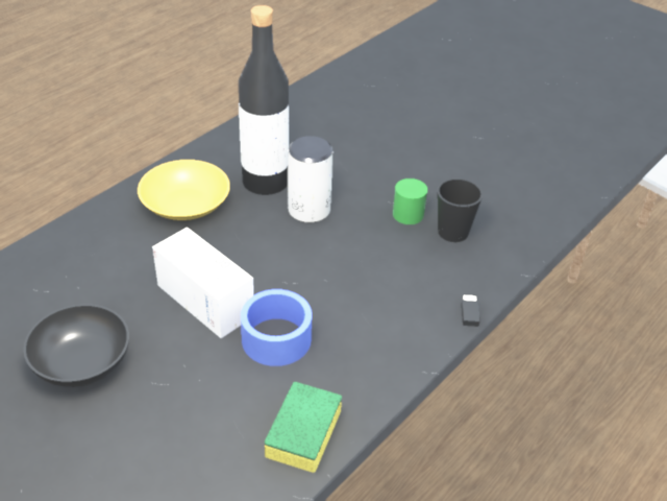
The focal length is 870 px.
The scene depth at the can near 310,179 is 129.2 cm.
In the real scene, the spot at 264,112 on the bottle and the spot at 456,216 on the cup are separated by 32.5 cm, point to point.
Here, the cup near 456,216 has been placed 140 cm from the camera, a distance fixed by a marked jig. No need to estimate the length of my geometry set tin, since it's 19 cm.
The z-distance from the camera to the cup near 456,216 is 140 cm.
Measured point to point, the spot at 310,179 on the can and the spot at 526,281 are 38.2 cm apart.
